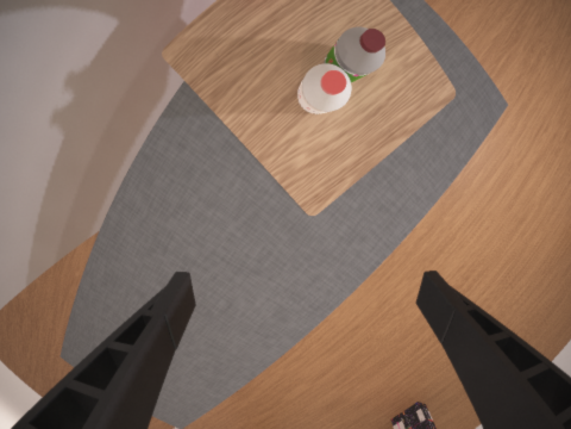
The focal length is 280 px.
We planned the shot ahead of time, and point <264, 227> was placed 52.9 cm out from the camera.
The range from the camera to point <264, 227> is 52.9 cm.
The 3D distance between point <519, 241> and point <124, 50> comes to 238 cm.
